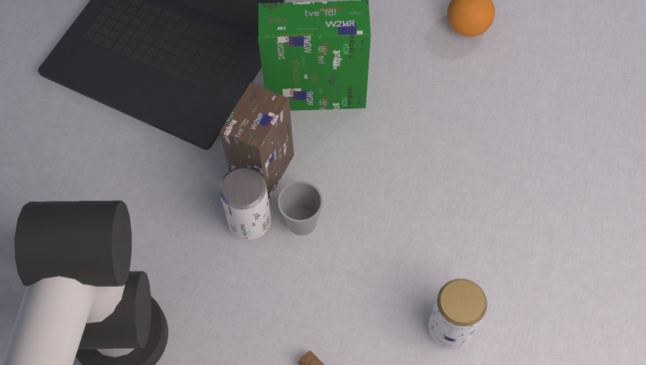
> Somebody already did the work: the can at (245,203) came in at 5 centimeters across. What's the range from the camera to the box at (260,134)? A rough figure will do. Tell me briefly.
It's 94 centimeters away.
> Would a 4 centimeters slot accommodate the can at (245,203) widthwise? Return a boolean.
False
